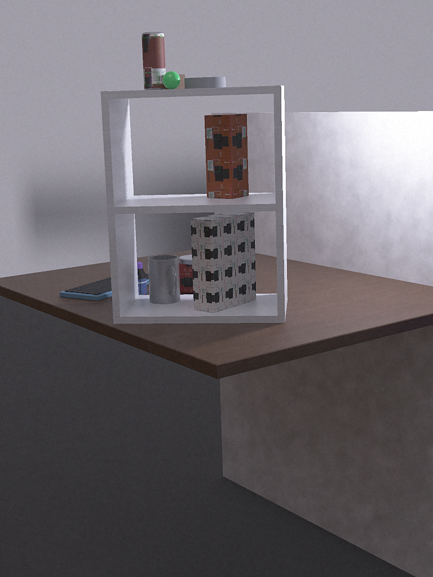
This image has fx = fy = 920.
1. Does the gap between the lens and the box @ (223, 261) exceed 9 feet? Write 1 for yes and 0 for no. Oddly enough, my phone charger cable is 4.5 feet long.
0
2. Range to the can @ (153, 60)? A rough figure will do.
The camera sees the can @ (153, 60) at a depth of 7 feet.
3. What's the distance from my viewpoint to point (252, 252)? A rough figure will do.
The camera depth at point (252, 252) is 7 feet.
